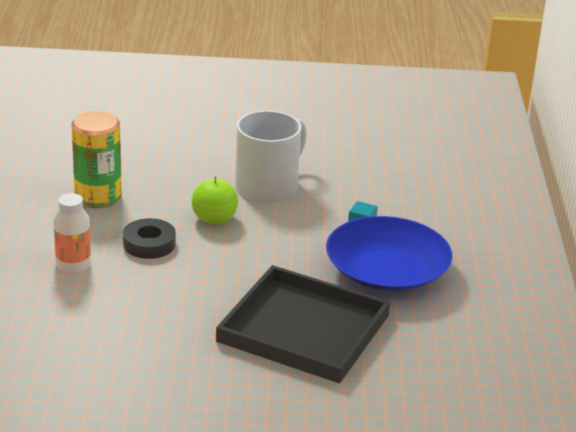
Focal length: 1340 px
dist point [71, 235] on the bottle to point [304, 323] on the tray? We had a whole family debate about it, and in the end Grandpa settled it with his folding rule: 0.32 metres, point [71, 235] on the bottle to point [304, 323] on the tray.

0.32 metres.

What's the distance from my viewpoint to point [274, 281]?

About 1.75 metres.

